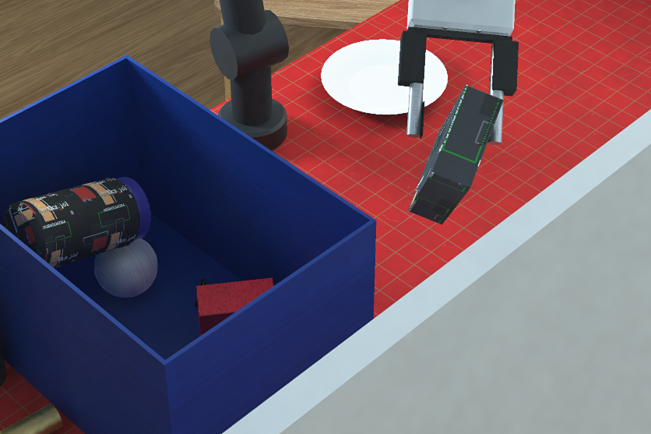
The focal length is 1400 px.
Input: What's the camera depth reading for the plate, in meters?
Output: 1.88
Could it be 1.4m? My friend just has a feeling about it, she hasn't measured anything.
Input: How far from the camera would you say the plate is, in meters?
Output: 1.88
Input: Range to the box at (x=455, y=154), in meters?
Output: 1.28
